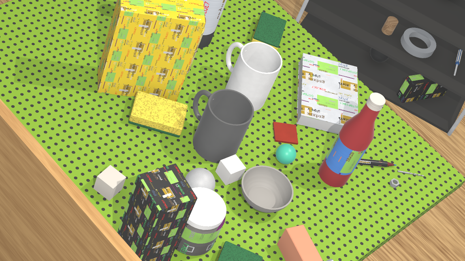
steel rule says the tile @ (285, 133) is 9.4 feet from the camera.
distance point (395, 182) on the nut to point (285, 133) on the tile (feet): 1.1
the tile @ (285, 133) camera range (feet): 9.4
